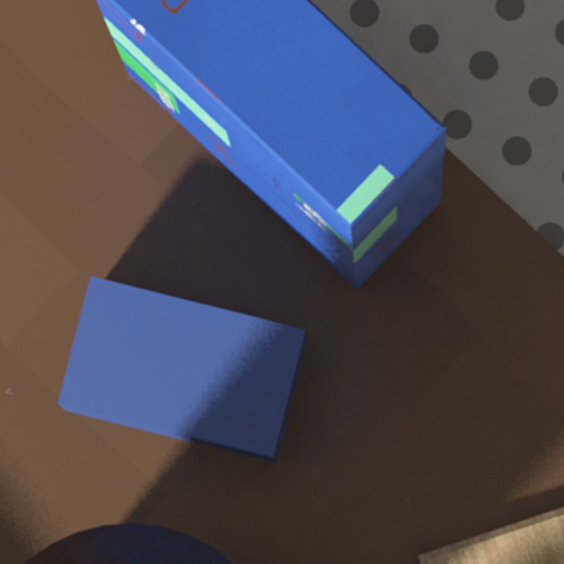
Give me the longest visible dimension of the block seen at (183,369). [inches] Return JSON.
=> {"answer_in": 2.4}
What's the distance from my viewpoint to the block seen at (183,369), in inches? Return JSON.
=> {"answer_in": 50.8}
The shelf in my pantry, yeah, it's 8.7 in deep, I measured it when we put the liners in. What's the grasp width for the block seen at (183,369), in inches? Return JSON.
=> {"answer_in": 1.5}
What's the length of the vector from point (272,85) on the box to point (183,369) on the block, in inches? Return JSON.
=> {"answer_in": 6.2}
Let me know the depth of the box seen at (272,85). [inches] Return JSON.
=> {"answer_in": 45.4}
